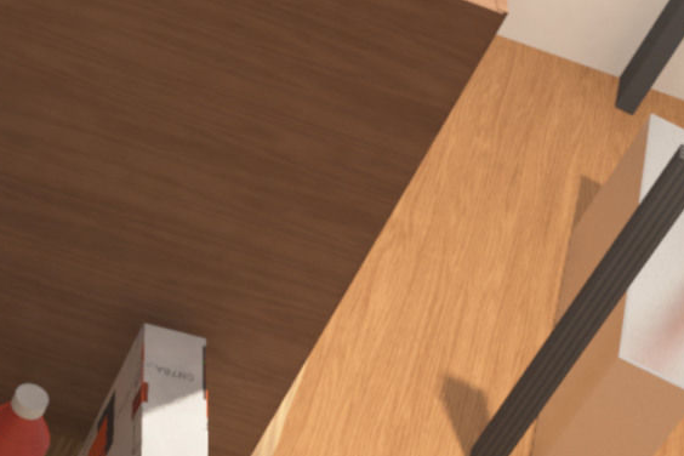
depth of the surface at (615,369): 315 cm
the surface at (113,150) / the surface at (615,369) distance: 172 cm
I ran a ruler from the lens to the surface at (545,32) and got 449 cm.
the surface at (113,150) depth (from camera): 159 cm
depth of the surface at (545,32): 449 cm
